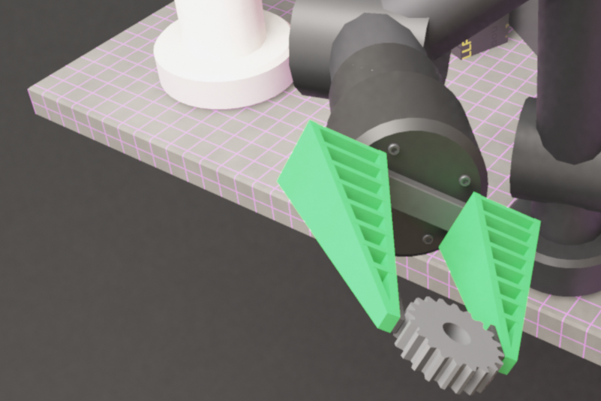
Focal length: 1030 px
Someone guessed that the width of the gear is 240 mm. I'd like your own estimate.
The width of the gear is 36 mm.
